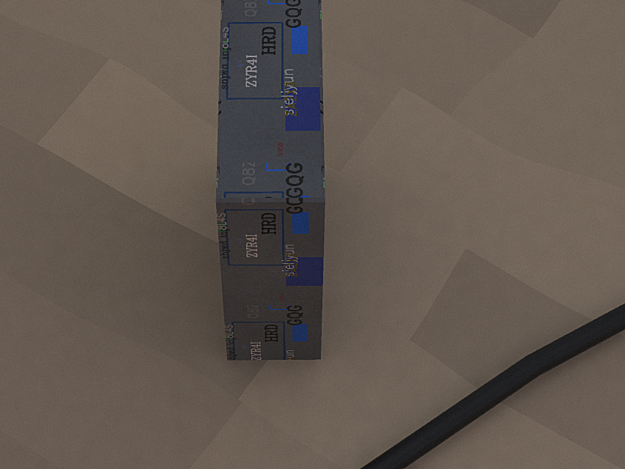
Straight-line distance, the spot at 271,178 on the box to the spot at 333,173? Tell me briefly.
The distance is about 10.2 centimetres.
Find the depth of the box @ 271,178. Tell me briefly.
39.7 centimetres.
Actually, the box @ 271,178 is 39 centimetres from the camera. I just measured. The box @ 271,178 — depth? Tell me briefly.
It's 39 centimetres away.
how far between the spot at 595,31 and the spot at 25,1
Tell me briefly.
Straight line: 18.5 centimetres.
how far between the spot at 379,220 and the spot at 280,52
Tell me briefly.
8.4 centimetres
